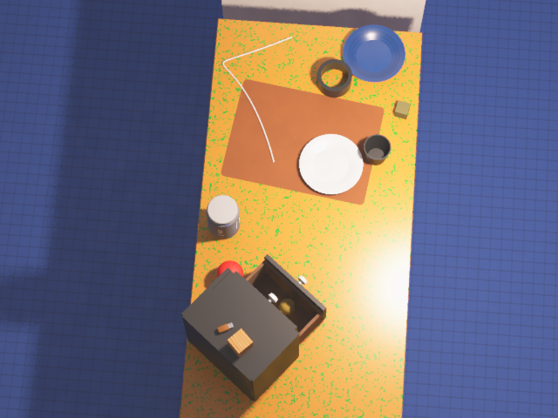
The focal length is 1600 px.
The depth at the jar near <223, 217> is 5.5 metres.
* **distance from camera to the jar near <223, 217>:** 5.5 metres
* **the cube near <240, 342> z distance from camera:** 5.13 metres
